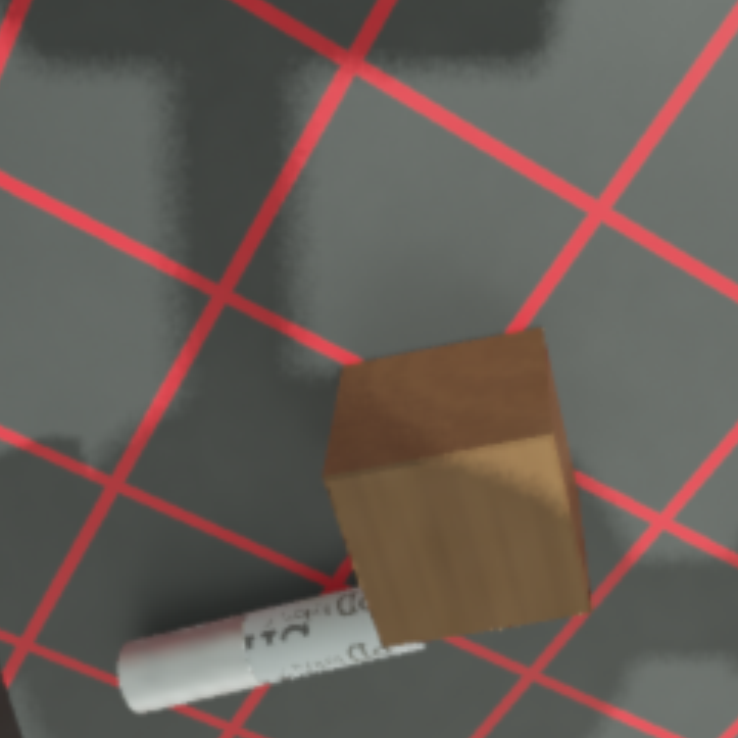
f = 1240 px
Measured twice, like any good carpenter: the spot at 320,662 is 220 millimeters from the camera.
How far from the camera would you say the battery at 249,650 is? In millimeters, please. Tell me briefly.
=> It's 221 millimeters away.
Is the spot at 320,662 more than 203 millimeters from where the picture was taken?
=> yes
